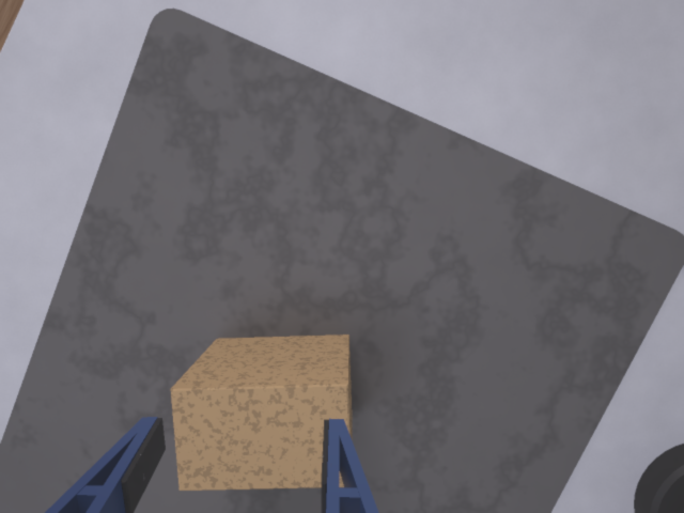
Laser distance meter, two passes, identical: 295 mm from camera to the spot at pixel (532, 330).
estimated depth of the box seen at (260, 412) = 223 mm
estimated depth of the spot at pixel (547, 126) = 280 mm
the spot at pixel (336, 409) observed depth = 222 mm
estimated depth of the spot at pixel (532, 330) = 295 mm
